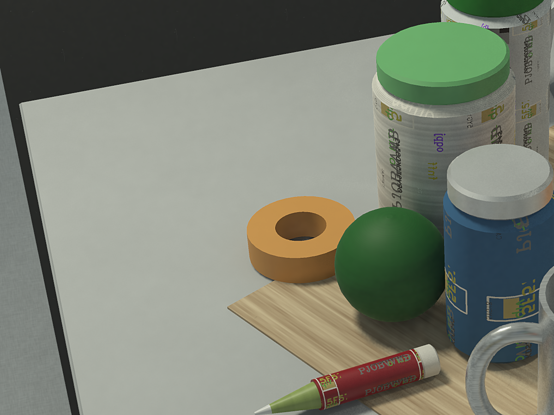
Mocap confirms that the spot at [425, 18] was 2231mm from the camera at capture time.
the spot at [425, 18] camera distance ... 2231mm
